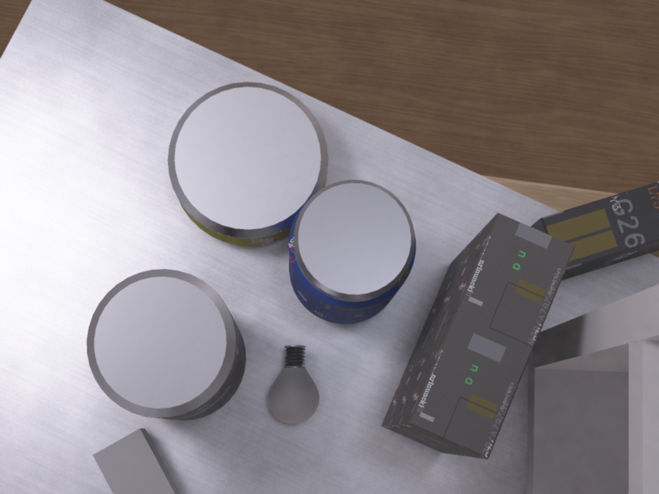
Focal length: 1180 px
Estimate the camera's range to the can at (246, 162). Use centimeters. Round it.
Measured from the camera, the can at (246, 162) is 62 centimetres away.
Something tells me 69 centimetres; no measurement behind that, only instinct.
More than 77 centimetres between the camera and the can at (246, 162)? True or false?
False
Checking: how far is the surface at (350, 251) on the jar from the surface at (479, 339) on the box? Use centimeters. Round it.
From the surface at (350, 251) on the jar to the surface at (479, 339) on the box it is 8 centimetres.
